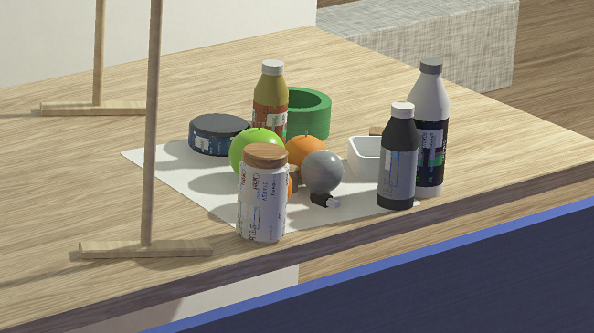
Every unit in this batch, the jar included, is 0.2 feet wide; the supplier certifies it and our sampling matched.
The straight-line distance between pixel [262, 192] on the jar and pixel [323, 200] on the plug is 0.6 feet.
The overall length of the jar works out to 0.4 feet.
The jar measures 0.2 feet across.
